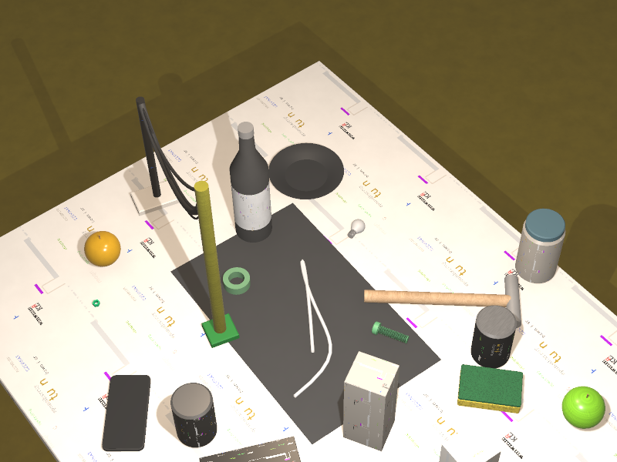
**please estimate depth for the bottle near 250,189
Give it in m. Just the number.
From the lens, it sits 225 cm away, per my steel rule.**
2.25

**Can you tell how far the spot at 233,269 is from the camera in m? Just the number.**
2.32

